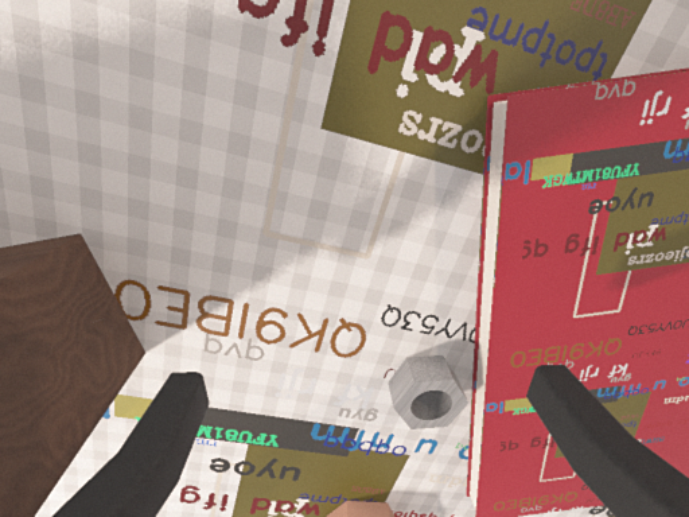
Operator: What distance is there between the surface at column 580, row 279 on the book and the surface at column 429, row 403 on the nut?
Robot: 7.5cm
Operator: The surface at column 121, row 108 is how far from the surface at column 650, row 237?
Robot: 16.1cm
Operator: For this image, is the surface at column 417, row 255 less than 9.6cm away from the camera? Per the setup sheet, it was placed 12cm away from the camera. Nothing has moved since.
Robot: no
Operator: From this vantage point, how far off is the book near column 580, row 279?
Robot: 11.3cm
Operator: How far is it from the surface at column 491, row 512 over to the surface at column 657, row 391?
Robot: 9.4cm
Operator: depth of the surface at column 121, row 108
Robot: 9.5cm
